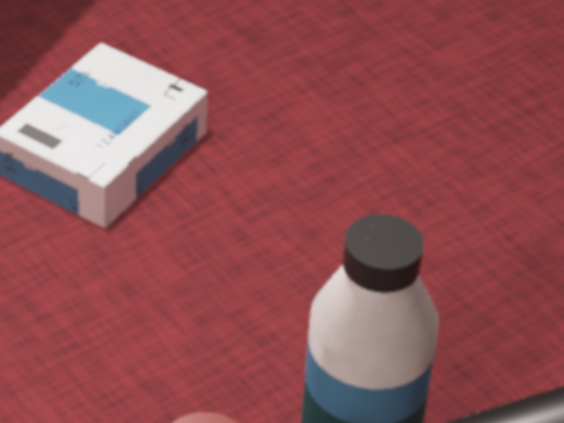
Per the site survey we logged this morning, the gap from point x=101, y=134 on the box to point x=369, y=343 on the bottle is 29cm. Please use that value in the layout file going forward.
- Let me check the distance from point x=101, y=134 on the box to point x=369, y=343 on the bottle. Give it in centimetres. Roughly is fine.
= 29
